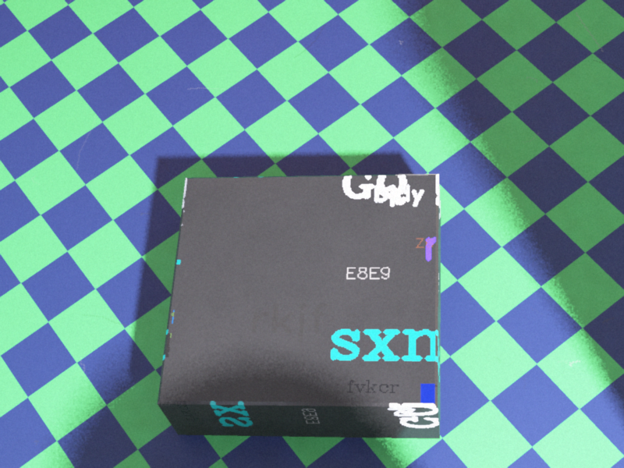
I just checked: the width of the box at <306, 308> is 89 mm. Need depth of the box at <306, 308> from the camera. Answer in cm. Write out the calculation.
Actual size = 8.9 cm (from the question)
Endpoints: (170, 303), (440, 306)
Size in pixels = sqrt((440 - 170)^2 + (306 - 303)^2) = 270 px
Focal length ≈ 1160 px
Distance from the camera = focal length * actual size / size in pixels = 1160 * 8.9 / 270 = 38.2 cm
